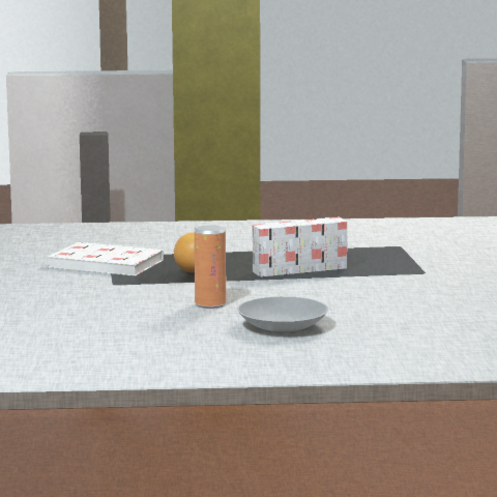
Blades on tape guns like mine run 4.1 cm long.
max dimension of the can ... 14 cm.
